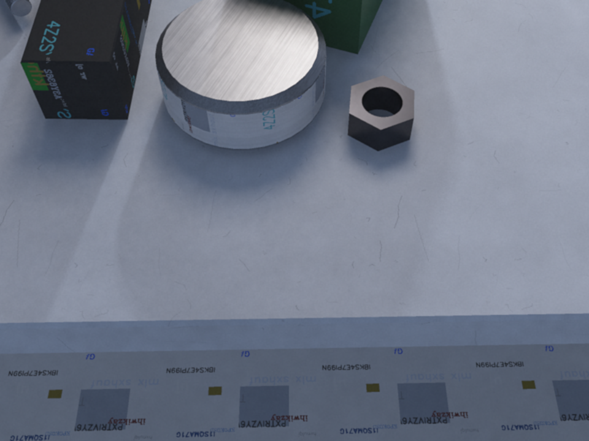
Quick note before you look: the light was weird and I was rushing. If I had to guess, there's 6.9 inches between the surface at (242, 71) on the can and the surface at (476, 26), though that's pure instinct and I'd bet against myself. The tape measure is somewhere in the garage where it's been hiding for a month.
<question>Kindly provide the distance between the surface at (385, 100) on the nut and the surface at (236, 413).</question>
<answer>Approx. 35.4 inches.</answer>
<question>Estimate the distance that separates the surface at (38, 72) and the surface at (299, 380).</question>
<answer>Approx. 36.6 inches.</answer>
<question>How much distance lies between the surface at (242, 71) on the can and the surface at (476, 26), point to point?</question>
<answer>Approx. 6 inches.</answer>
